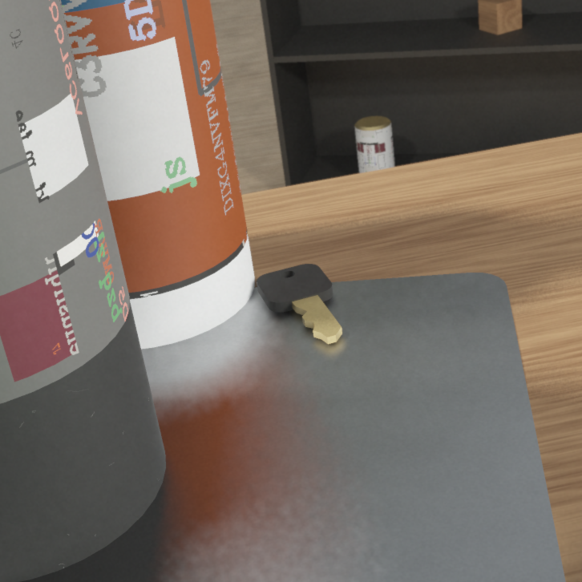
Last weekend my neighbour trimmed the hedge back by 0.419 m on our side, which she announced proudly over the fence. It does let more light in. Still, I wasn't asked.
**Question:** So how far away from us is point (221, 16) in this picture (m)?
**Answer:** 3.276 m.

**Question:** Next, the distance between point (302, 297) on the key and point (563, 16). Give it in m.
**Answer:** 1.695 m.

